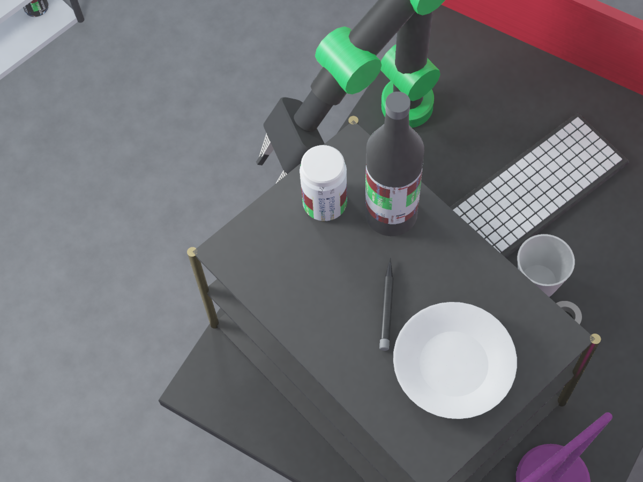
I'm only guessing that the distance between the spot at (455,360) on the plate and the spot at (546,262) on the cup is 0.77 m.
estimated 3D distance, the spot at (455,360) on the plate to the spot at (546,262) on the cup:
0.43 m.
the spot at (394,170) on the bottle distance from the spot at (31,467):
1.37 m.
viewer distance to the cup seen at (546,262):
1.93 m.
